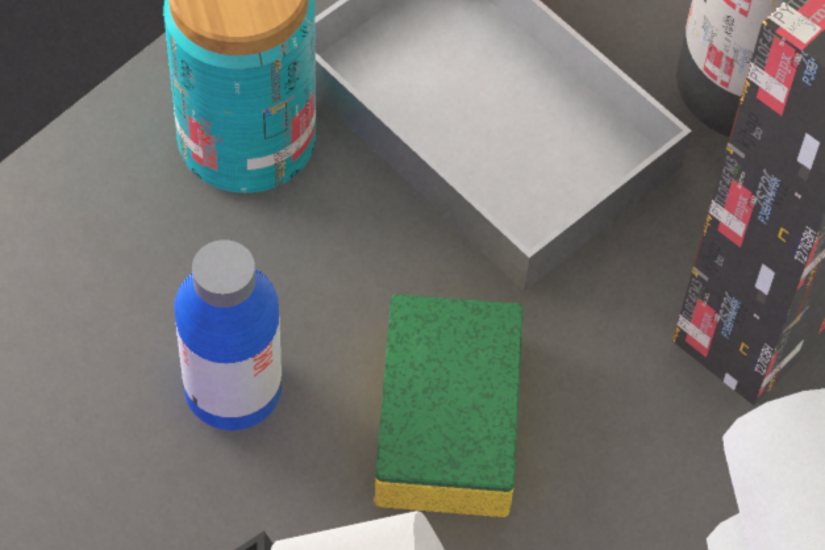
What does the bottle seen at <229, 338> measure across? 50mm
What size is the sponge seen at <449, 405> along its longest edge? 111mm
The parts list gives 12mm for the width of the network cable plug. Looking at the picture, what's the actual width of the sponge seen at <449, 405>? 69mm
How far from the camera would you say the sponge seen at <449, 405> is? 1098mm
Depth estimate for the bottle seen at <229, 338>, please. 1056mm
